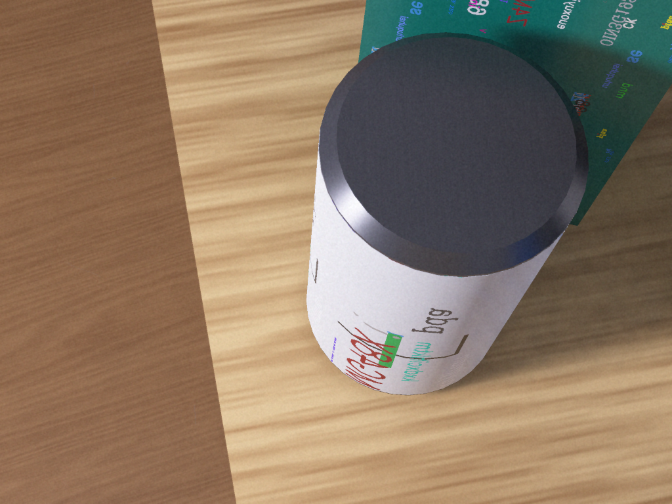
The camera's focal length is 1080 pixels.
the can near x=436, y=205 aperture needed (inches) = 2.6
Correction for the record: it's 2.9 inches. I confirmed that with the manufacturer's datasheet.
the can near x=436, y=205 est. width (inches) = 2.9
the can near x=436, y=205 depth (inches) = 11.3
